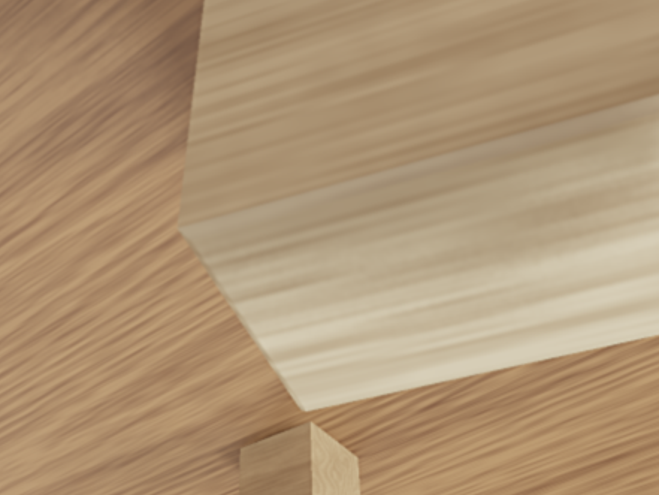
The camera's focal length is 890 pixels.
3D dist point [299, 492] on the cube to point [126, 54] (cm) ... 13.7
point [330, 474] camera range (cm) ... 26
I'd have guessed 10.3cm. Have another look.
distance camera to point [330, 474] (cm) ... 26
